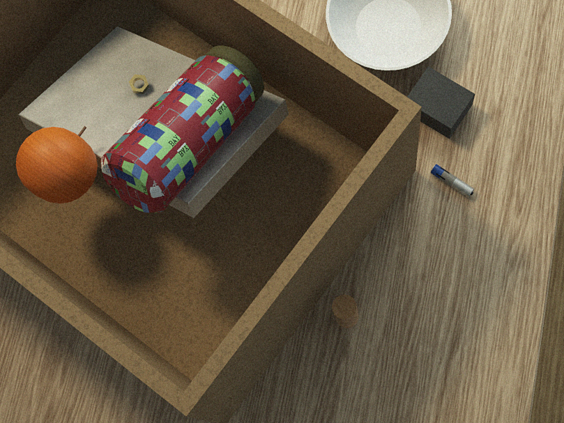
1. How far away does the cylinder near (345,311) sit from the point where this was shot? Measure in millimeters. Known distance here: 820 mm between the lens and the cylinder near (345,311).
820
